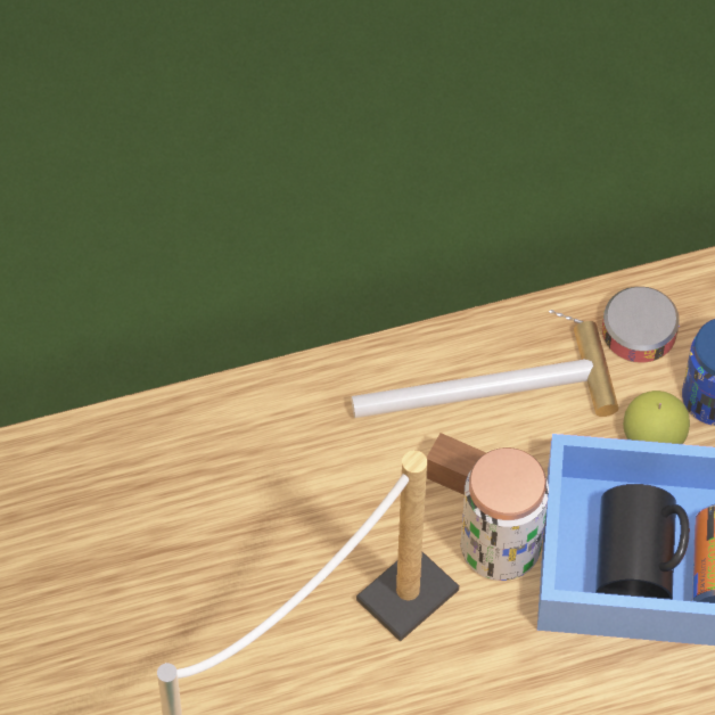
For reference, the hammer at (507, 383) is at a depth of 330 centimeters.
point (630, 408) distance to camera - 325 centimeters
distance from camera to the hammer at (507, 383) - 330 centimeters
